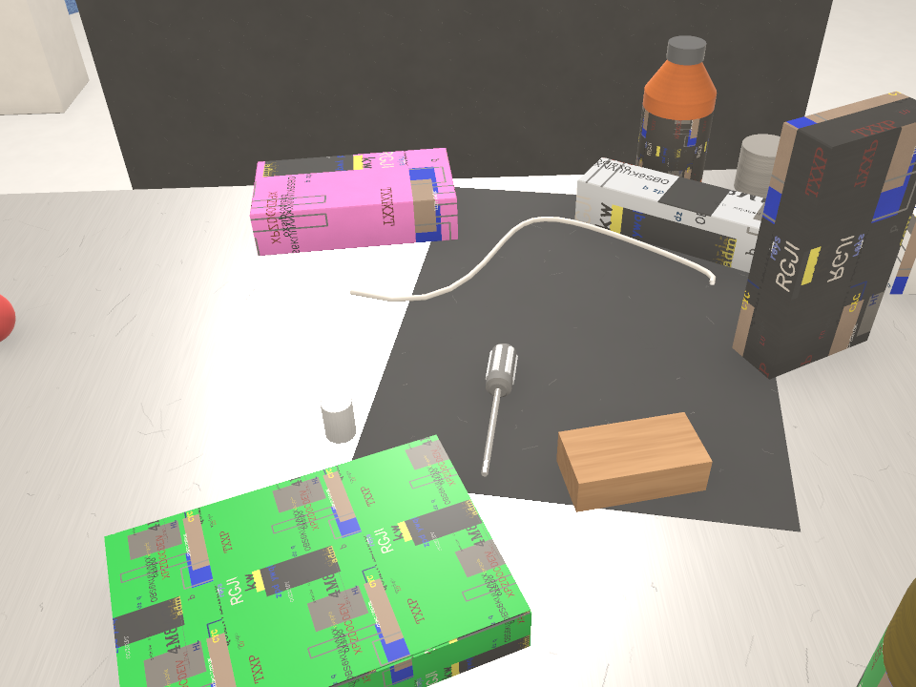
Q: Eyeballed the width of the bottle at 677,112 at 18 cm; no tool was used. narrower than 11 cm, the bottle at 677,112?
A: yep
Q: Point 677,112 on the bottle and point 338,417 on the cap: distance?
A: 38.5 cm
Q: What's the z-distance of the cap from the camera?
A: 52.8 cm
